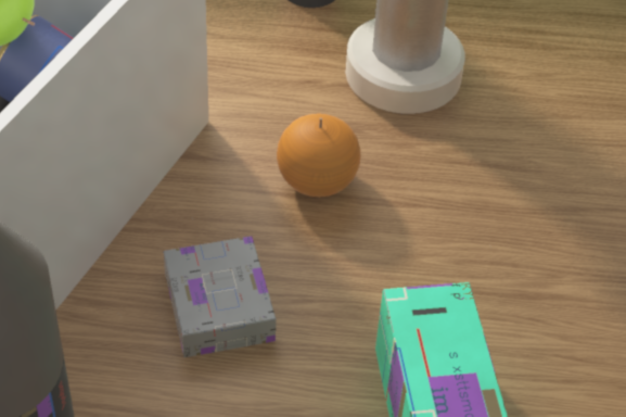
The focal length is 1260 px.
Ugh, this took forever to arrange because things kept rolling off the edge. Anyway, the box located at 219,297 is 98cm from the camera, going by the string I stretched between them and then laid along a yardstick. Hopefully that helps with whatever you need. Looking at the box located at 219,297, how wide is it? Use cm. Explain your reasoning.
Distance from the camera = 98.0 cm (given)
Opposite edges: (173, 304), (266, 287)
Size in pixels = √((266 − 173)² + (304 − 287)²) = 95 px
Physical size = distance from the camera × size in pixels / focal length = 98.0 × 95 / 1260 = 7.4 cm
